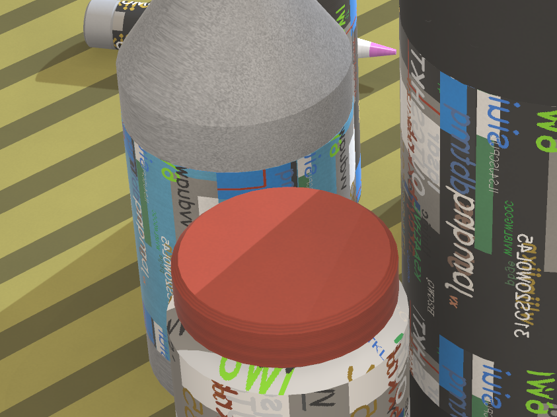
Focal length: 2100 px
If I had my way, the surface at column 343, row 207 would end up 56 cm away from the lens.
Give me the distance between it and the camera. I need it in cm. ~55.3 cm
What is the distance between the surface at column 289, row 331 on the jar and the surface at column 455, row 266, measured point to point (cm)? ~5.8 cm
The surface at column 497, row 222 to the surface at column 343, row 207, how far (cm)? ~4.3 cm
